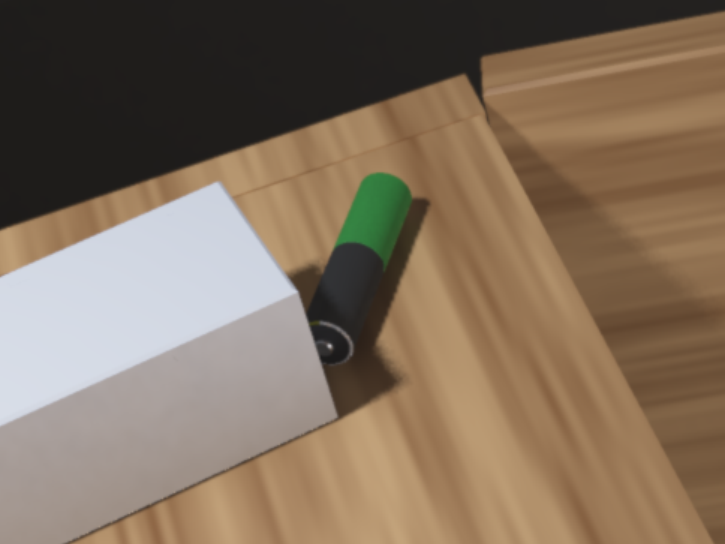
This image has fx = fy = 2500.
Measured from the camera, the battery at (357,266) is 0.46 m away.
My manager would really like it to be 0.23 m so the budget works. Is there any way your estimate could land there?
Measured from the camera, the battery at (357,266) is 0.46 m away.
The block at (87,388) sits 0.418 m from the camera.
